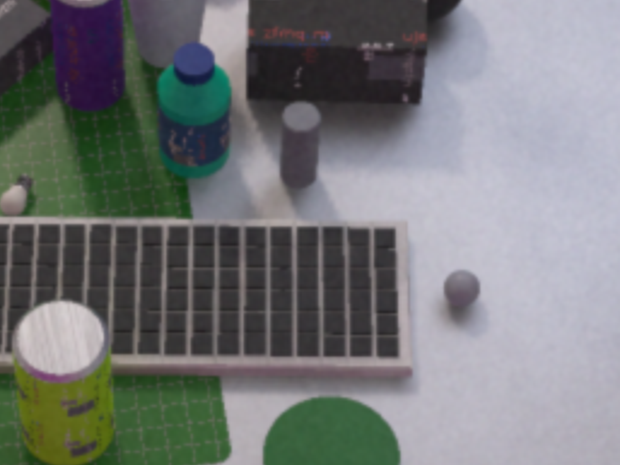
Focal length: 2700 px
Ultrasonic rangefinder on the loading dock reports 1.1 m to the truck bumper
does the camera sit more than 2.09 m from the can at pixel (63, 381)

no

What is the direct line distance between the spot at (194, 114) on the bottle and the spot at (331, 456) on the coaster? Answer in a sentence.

The straight-line distance between the spot at (194, 114) on the bottle and the spot at (331, 456) on the coaster is 0.27 m.

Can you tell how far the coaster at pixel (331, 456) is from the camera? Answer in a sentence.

Measured from the camera, the coaster at pixel (331, 456) is 1.9 m away.

